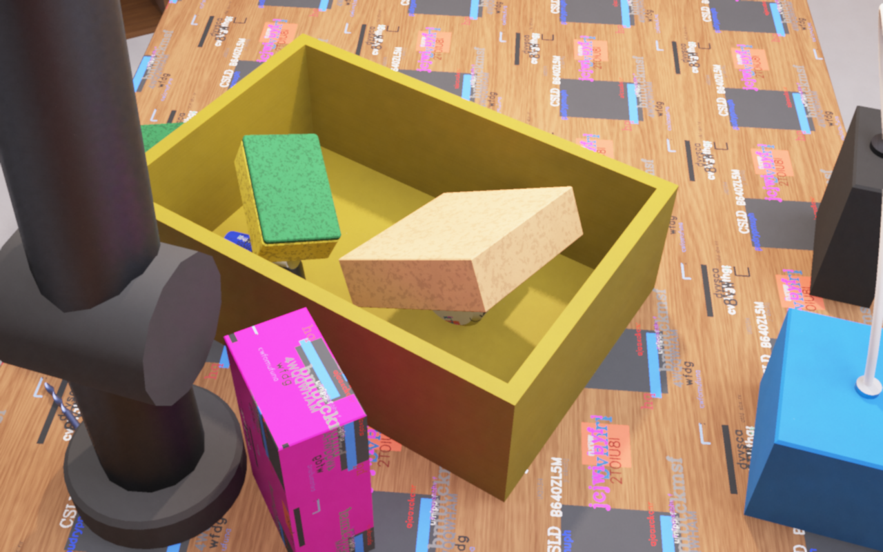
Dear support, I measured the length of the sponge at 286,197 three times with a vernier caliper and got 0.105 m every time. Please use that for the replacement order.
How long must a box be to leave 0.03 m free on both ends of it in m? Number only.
0.165
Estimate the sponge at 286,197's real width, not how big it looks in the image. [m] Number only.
0.071
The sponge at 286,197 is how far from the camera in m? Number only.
0.845
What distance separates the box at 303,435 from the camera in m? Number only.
0.622
